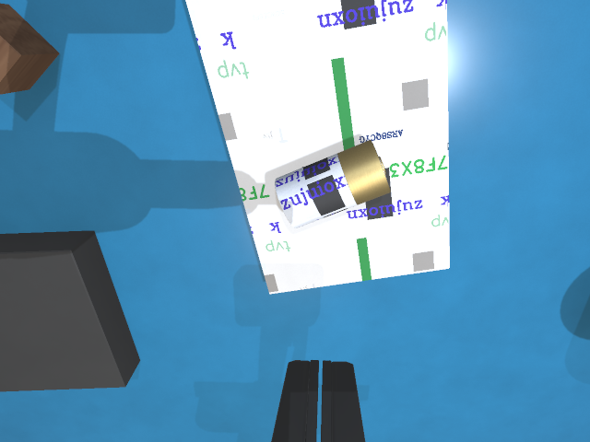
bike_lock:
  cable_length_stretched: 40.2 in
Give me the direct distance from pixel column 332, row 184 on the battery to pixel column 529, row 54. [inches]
5.8 in.
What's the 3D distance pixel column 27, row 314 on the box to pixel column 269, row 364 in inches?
7.5 in.
